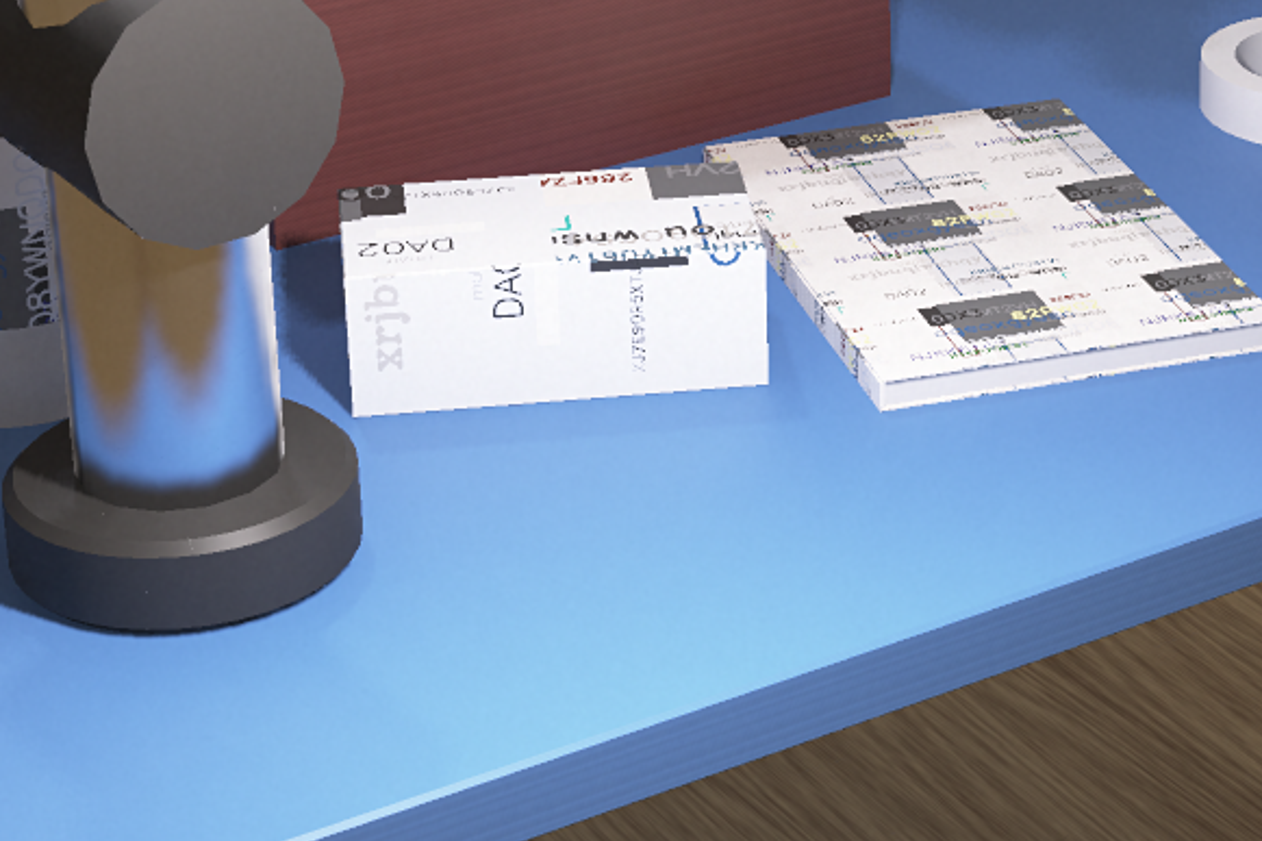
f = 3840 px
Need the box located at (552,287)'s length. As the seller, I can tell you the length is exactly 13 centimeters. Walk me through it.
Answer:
Physical size = 13.0 cm (as stated)
No estimate is needed, so the answer is 13.0 cm.
